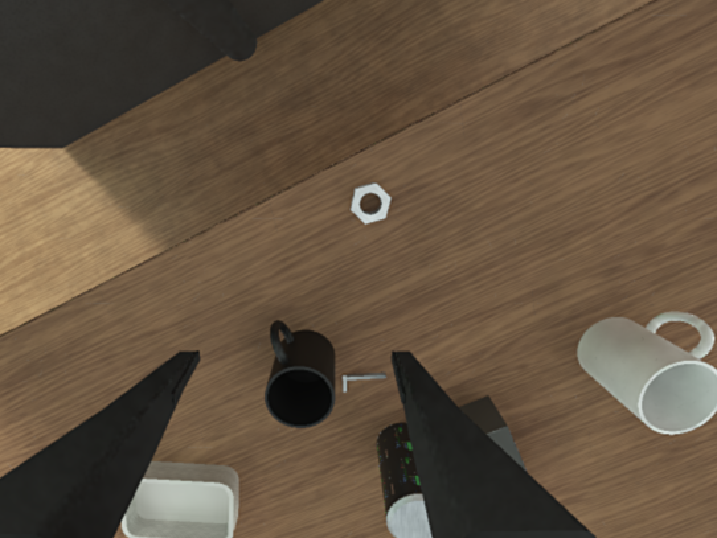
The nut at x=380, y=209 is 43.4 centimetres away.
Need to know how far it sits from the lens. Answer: 43.4 centimetres
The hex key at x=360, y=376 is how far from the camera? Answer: 50.5 centimetres
